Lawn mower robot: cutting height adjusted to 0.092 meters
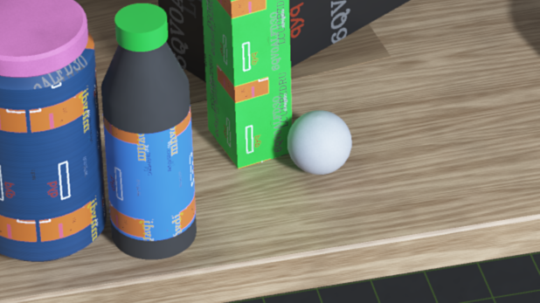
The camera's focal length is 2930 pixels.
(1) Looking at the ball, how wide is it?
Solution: The ball: about 0.04 meters.
